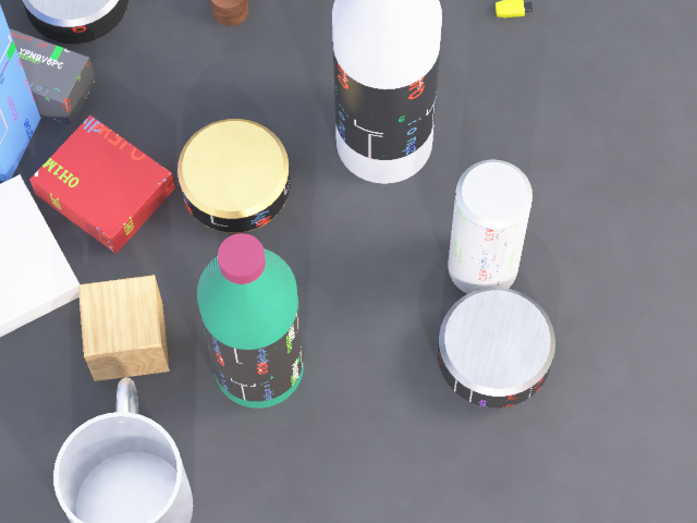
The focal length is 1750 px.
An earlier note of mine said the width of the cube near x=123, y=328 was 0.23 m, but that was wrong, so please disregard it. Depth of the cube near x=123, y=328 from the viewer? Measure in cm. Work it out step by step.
Physical size ≈ 5.8 cm
Edges: (82, 333), (163, 323)
Size in pixels = √((163 − 82)² + (333 − 323)²) = 82 px
Distance from the camera = focal length × physical size ÷ size in pixels = 1750 × 5.8 ÷ 82 = 123.8 cm
